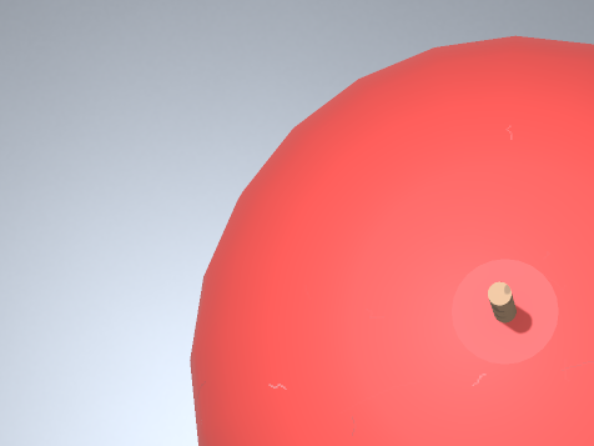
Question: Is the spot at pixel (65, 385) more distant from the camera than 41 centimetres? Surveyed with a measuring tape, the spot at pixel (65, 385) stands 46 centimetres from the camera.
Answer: Yes

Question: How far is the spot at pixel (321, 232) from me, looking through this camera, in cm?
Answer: Depth: 37 centimetres.

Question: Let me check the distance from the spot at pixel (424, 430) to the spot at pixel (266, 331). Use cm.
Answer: I get 3 centimetres.

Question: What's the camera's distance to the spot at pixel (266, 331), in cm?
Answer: 37 centimetres.

